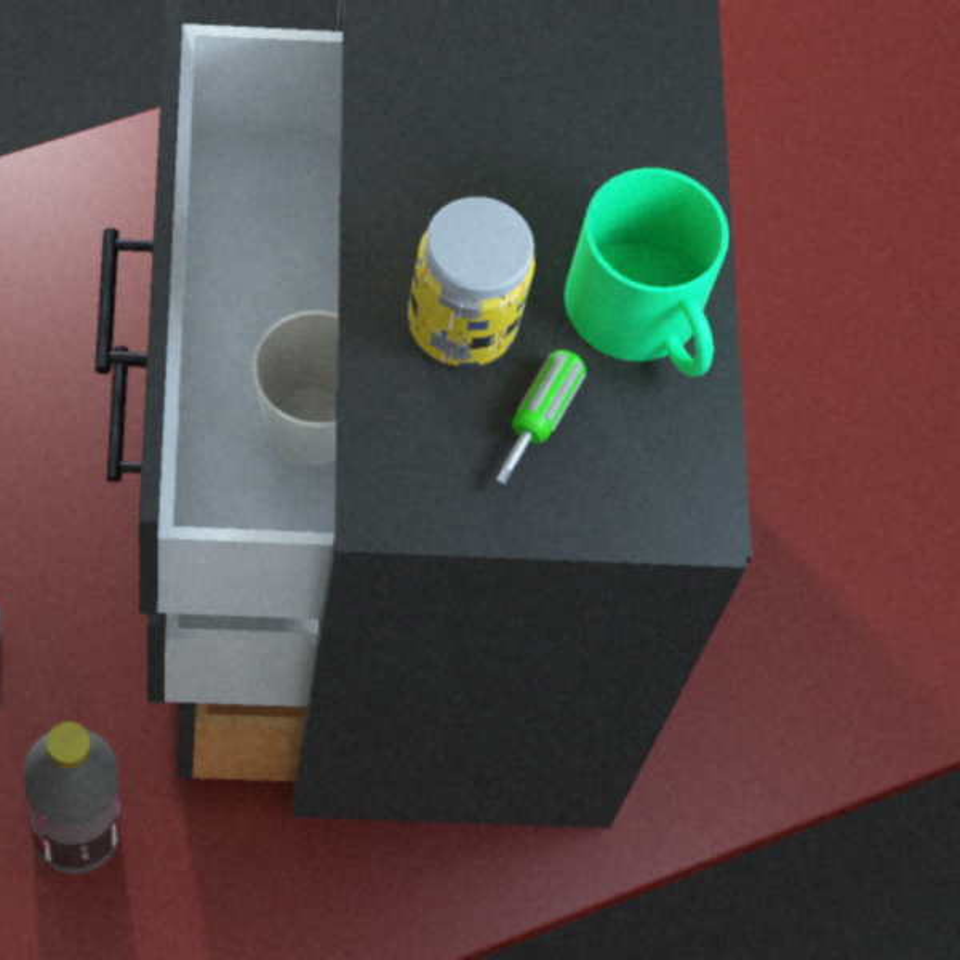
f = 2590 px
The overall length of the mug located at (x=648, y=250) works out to 0.4 ft.
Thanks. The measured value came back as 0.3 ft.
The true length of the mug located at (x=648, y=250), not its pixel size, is 0.3 ft.
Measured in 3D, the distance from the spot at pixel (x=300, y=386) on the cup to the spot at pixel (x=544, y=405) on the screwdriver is 0.6 ft.
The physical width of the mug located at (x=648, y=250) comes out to 0.2 ft.
